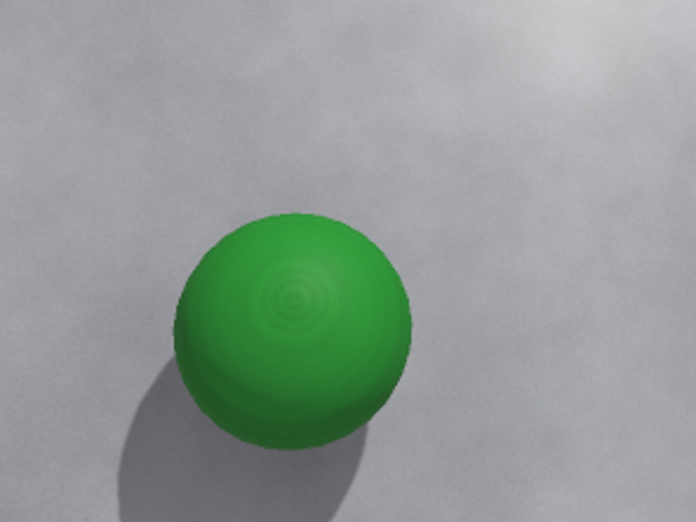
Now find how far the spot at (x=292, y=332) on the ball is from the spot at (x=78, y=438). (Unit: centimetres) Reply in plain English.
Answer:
roughly 7.8 centimetres
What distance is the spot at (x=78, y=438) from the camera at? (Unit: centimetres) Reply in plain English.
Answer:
28.2 centimetres from the camera.
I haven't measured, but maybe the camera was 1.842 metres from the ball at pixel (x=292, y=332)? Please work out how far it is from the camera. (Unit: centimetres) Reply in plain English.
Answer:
Roughly 23.4 centimetres.
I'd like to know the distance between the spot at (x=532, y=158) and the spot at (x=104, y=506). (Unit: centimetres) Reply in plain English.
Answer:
They're about 14.9 centimetres apart.
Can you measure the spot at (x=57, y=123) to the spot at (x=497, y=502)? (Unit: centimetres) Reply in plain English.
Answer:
Around 16 centimetres, point to point.
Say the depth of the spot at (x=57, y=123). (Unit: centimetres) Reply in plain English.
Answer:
About 30.7 centimetres from the camera.
